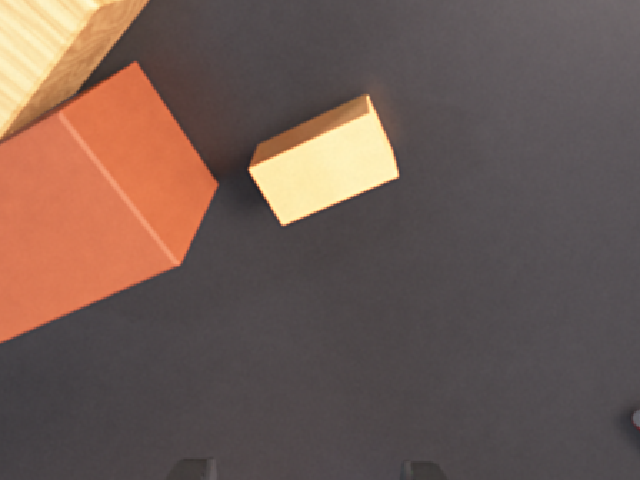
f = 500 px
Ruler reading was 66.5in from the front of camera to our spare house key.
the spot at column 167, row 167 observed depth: 5.8in
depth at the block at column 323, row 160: 5.9in
